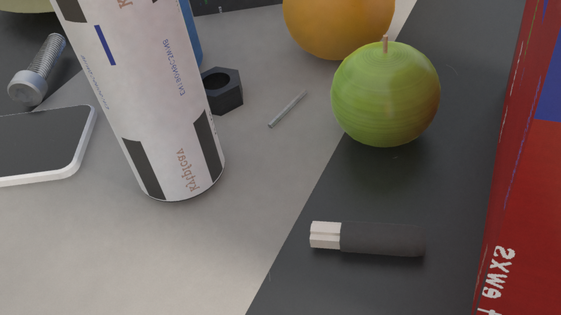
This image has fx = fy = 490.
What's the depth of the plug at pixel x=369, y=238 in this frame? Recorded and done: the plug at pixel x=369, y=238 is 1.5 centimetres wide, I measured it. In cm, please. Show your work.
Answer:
Physical span ~ 1.5 cm (given)
Edge pixels: (367, 253), (369, 222)
Span in pixels = sqrt((369 - 367)**2 + (253 - 222)**2) = 31 px
Distance = focal length * physical span / span in pixels = 490 * 1.5 / 31 = 23.7 cm
